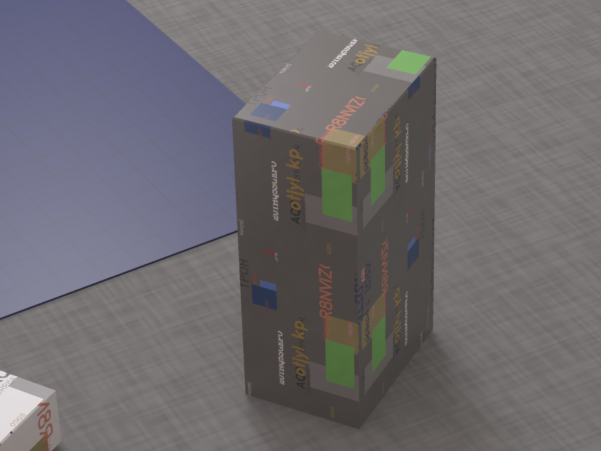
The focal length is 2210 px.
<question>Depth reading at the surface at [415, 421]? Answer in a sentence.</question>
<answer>The camera is separated from the surface at [415, 421] by 42.2 in.</answer>
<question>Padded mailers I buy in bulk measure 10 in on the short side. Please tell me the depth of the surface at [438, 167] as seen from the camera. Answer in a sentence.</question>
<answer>The camera sees the surface at [438, 167] at a depth of 49.3 in.</answer>
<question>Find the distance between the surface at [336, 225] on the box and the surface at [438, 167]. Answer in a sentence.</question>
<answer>A straight line from the surface at [336, 225] on the box to the surface at [438, 167] would be 10.2 in long.</answer>
